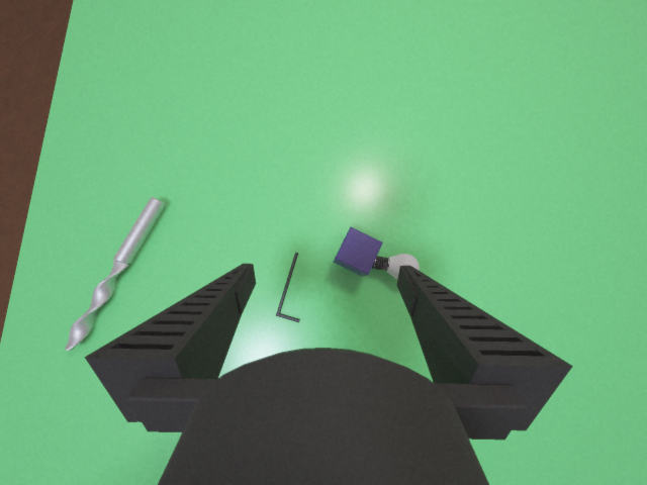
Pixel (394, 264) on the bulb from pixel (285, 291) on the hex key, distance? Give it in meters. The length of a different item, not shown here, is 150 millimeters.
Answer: 0.092 meters
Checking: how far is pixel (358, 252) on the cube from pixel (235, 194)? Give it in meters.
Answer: 0.124 meters
